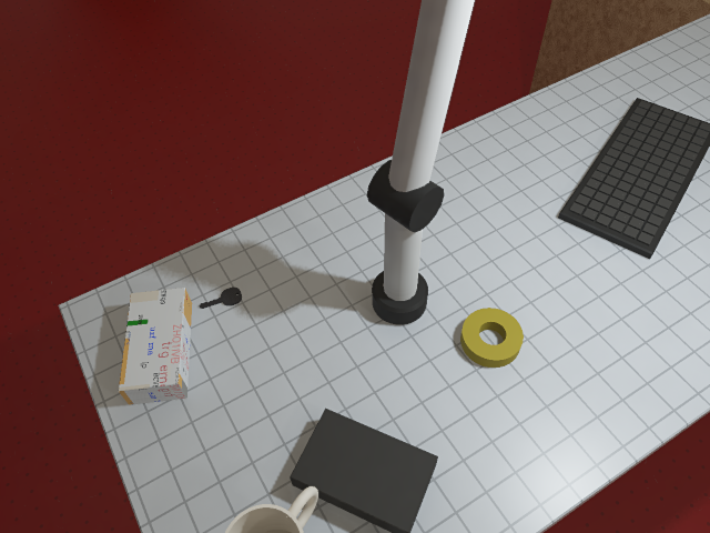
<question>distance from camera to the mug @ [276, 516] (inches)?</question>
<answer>approximately 22.4 in</answer>
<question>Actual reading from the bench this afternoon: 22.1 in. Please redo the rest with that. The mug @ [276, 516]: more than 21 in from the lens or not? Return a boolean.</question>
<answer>true</answer>
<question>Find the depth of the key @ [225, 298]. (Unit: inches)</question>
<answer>approximately 30.3 in</answer>
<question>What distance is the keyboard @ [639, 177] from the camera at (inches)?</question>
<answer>approximately 33.8 in</answer>
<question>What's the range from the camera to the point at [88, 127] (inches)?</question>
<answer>approximately 84.3 in</answer>
